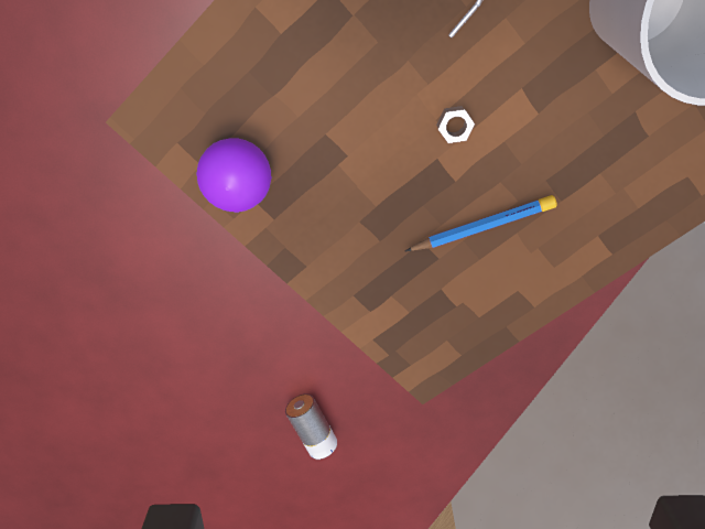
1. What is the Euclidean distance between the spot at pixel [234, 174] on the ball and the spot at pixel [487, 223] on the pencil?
It's about 0.171m.
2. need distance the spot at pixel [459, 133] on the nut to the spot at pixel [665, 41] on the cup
I'd say 0.124m.
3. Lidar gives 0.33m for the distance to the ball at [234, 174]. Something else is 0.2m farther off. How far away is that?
That would be 0.53m.
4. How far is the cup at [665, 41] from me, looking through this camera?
0.321m from the camera.
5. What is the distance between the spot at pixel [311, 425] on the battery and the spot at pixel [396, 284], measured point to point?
Straight line: 0.137m.
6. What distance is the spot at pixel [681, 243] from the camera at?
0.849m from the camera.
